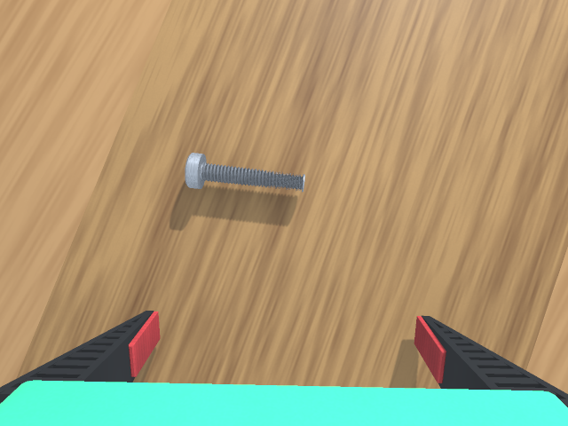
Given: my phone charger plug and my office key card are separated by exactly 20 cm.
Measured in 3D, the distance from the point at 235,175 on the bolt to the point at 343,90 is 6.3 cm.
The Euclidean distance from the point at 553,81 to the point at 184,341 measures 20.4 cm.
